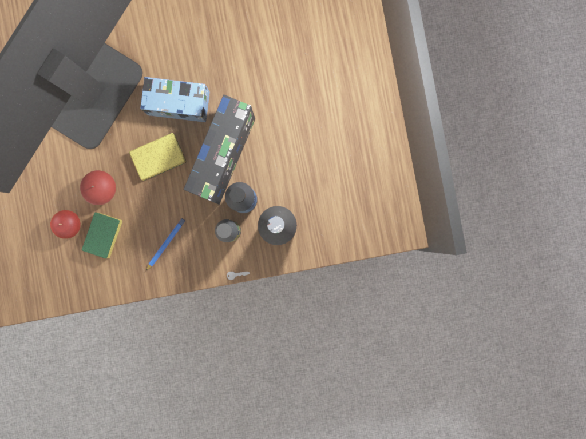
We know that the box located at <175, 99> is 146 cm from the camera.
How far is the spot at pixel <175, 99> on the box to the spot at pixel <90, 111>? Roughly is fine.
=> roughly 21 cm
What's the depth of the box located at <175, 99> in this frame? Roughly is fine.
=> 146 cm
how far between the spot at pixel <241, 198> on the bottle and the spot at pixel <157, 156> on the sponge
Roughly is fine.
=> roughly 27 cm
